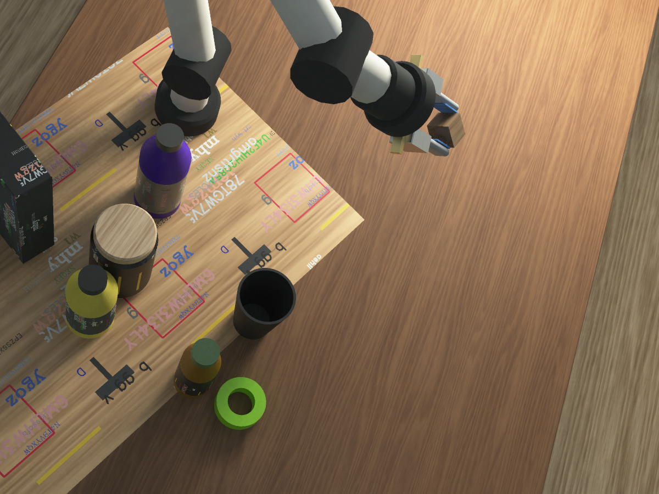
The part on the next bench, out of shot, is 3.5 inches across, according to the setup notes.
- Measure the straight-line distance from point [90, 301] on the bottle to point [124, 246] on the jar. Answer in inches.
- Approximately 2.7 inches.
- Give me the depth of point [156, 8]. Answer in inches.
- Approximately 50.3 inches.
